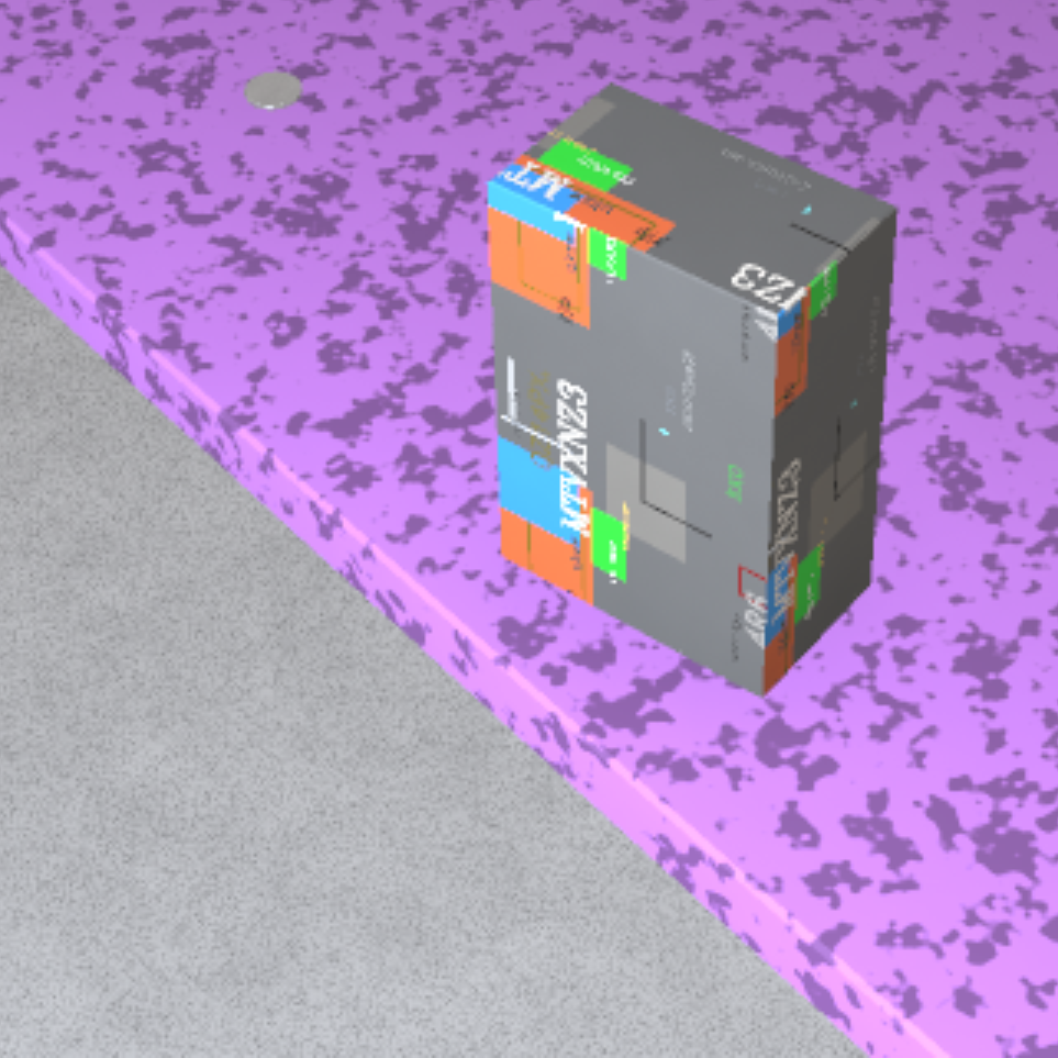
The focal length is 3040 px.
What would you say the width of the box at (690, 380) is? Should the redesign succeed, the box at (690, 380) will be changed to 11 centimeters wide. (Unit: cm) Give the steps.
Depth ≈ 93.6 cm
Edges: (495, 376), (880, 404)
Span in the image = √((880 - 495)² + (404 - 376)²) = 386 px
Actual span = depth × span in the image / focal length = 93.6 × 386 / 3040 = 11.9 cm
